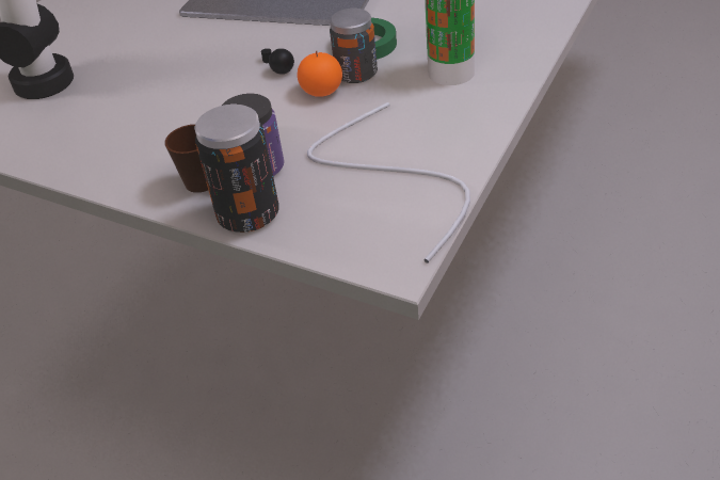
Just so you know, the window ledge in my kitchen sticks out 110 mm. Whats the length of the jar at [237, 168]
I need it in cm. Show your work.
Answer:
Distance ≈ 100.0 cm
Edge pixels: (221, 105), (252, 229)
Span in the image = √((252 − 221)² + (229 − 105)²) = 128 px
Focal length ≈ 790 px
Physical span = distance × span in the image ÷ focal length = 100.0 × 128 ÷ 790 = 16.2 cm
